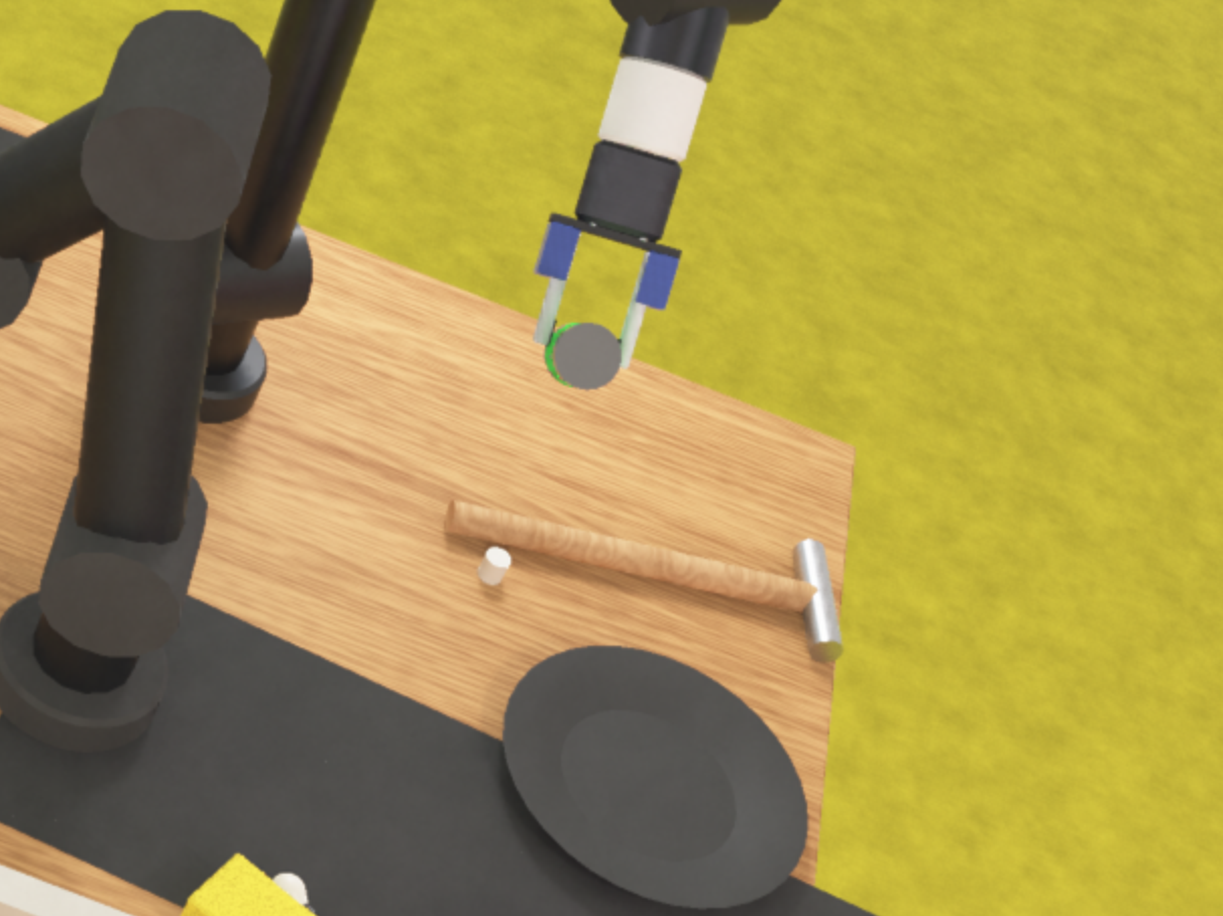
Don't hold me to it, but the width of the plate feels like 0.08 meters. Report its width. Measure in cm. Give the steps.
Distance from the camera ≈ 214.1 cm
Opposite edges: (517, 684), (794, 869)
Apparent span = √((794 - 517)² + (869 - 684)²) = 333 px
Focal length ≈ 2920 px
Physical span = distance from the camera × apparent span / focal length = 214.1 × 333 / 2920 = 24.4 cm
